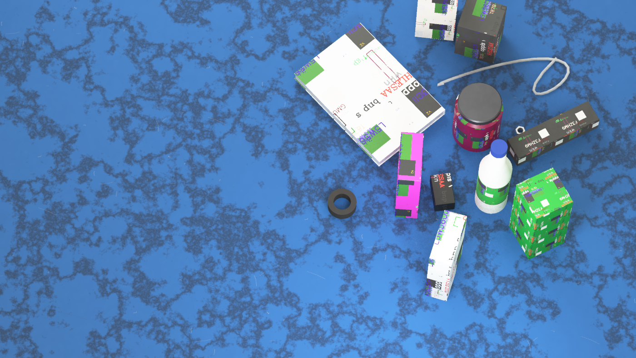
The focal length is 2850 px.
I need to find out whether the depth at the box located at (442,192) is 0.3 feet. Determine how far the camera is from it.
~17.2 feet

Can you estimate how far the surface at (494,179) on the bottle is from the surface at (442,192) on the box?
~0.5 feet

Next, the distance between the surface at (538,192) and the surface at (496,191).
~0.4 feet

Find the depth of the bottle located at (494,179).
~16.9 feet

